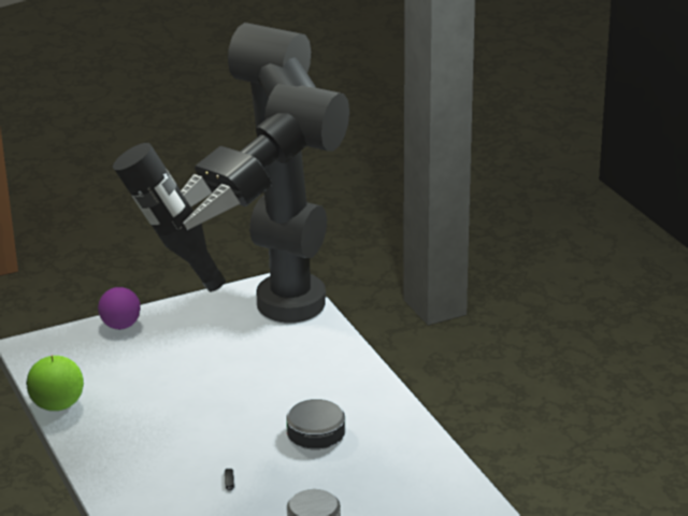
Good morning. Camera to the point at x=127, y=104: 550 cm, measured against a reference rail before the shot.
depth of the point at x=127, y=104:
550 cm
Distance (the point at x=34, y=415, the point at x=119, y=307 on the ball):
26 cm
